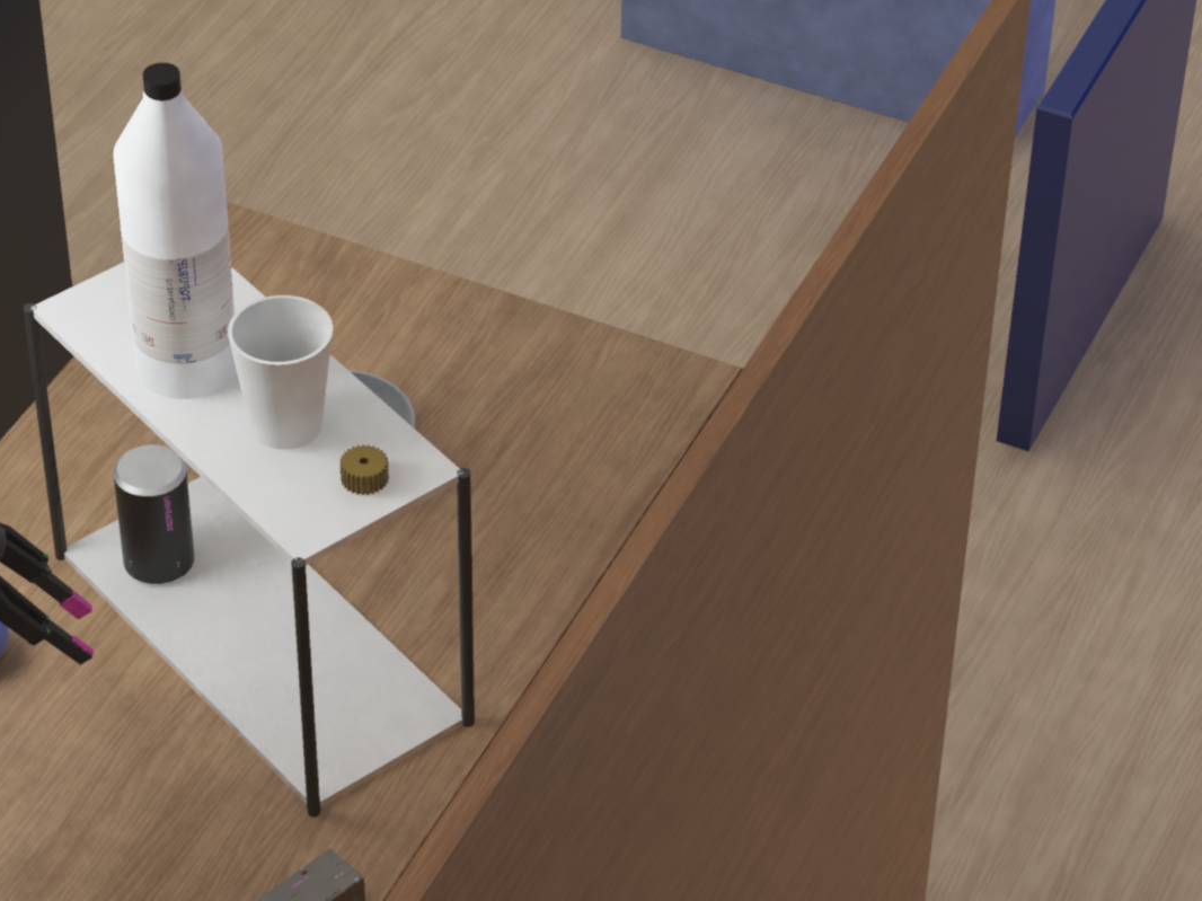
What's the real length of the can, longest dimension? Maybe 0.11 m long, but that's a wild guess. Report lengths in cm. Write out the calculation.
Depth: about 326.0 cm
Opposite edges: (147, 445), (160, 584)
Size in pixels = sqrt((160 - 147)^2 + (584 - 445)^2) = 140 px
Focal length: about 3590 px
True size = depth * size in pixels / focal length = 326.0 * 140 / 3590 = 12.7 cm
